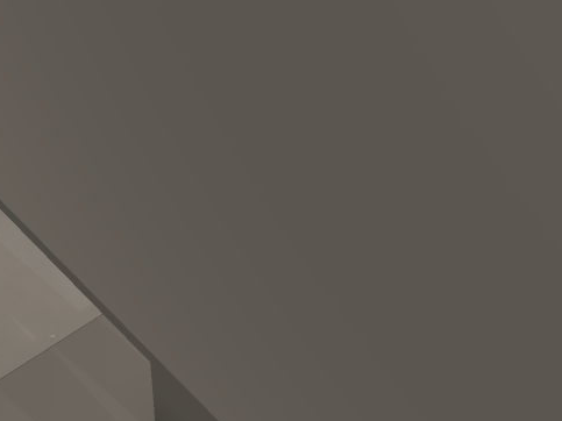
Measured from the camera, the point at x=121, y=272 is 49.7 cm away.
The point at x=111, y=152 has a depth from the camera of 43.9 cm.
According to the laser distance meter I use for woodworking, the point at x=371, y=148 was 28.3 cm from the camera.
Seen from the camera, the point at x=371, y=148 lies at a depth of 28.3 cm.
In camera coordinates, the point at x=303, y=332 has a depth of 36.3 cm.
